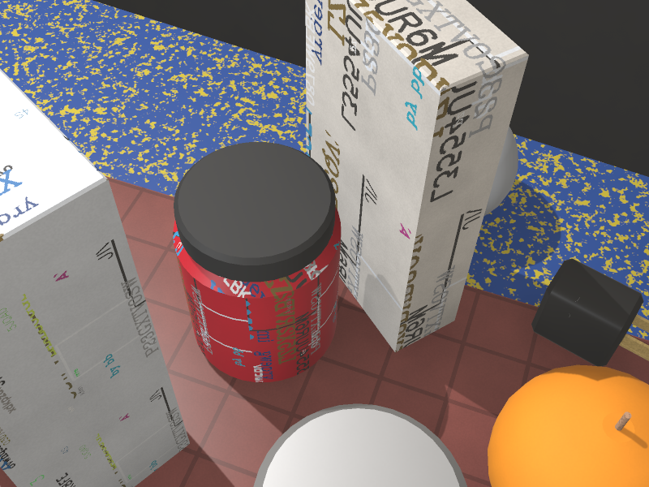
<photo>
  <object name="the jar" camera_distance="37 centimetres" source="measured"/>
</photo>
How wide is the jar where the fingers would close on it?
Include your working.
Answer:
Depth ≈ 37.0 cm (as stated)
Opposite edges: (178, 262), (339, 262)
Apparent size = 339 − 178 = 161 px
Focal length ≈ 780 px
True size = depth × apparent size / focal length = 37.0 × 161 / 780 = 7.6 cm
